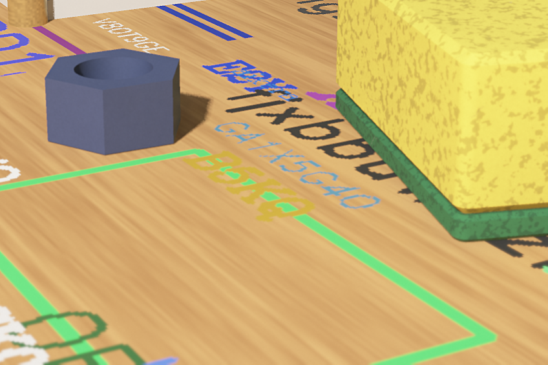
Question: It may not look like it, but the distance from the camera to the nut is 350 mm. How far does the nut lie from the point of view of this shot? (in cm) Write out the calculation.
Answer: Distance ≈ 35.0 cm (from the question)
There's nothing to calculate: the depth is 35.0 cm.
